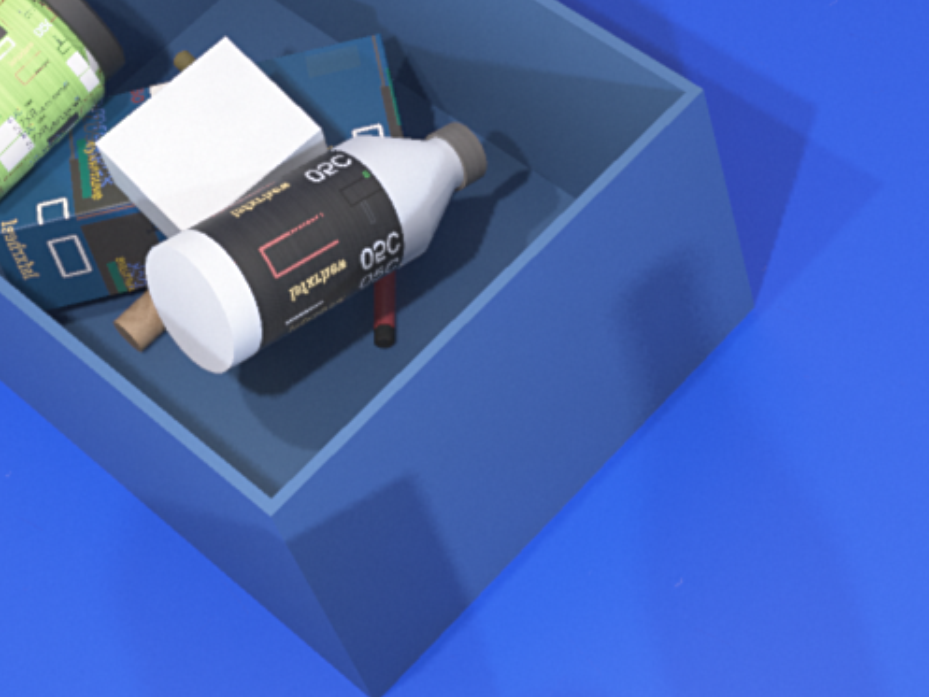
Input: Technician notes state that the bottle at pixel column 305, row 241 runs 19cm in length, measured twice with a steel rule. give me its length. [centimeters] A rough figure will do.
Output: It's 19cm long.
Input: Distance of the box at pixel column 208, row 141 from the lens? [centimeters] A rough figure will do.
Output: That's 131cm.
